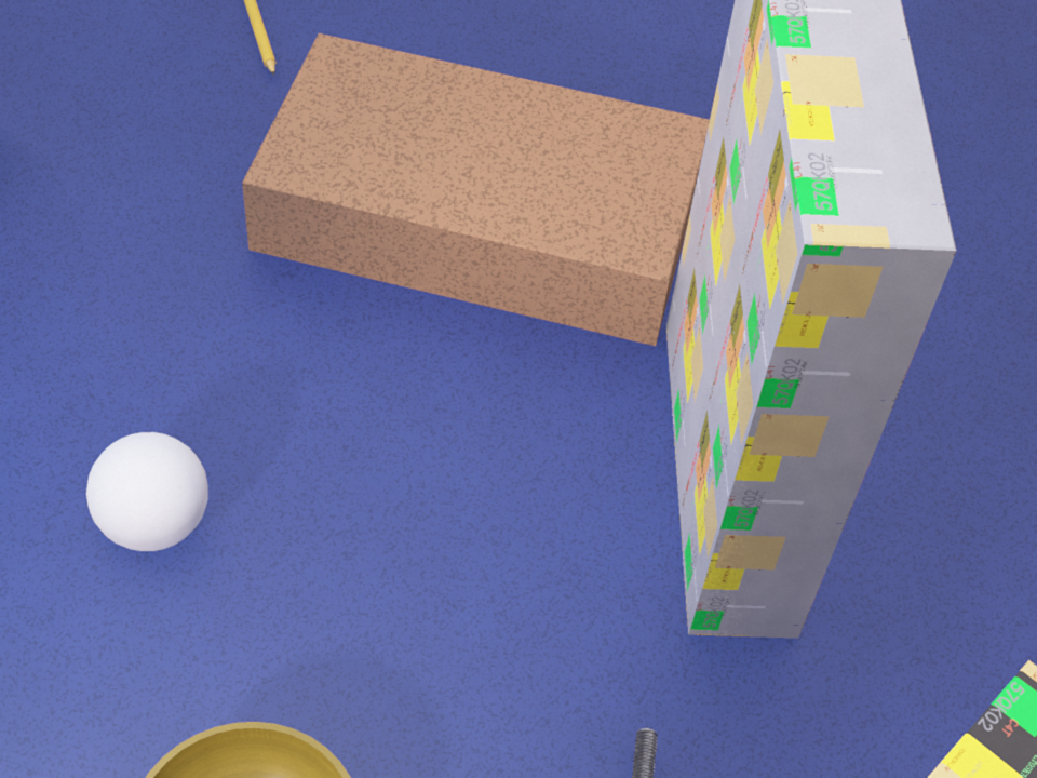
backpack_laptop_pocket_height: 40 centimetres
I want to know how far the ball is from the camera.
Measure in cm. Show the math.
Physical size ≈ 5.5 cm
Endpoints: (105, 534), (189, 449)
Apparent size = sqrt((189 - 105)^2 + (534 - 449)^2) = 120 px
Focal length ≈ 1630 px
Depth = focal length * physical size / apparent size = 1630 * 5.5 / 120 = 74.7 cm
